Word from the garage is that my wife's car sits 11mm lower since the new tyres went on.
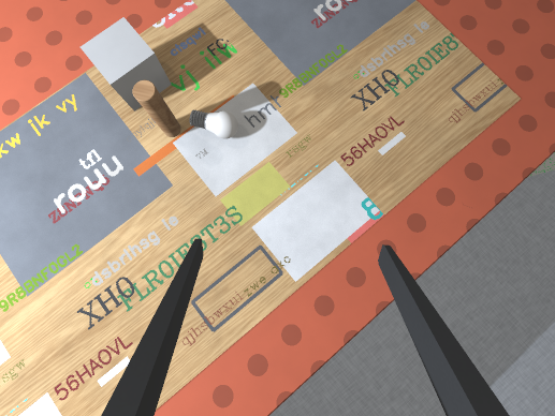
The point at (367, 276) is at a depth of 286mm.
